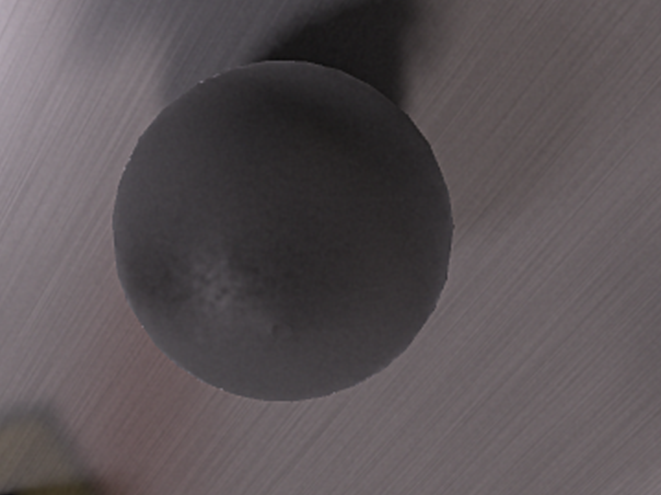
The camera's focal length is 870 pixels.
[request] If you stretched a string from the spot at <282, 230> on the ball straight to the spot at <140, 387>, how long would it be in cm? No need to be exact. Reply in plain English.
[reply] That's roughly 10 cm.
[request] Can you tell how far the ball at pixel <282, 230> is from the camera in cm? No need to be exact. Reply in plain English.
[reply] I'd estimate 12 cm.
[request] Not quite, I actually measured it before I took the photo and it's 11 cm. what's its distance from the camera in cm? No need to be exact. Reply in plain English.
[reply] The camera is 11 cm from the ball at pixel <282, 230>.
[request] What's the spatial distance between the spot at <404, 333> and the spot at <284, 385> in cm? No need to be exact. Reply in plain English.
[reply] 2 cm
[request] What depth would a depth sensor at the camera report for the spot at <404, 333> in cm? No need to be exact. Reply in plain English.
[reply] 12 cm.
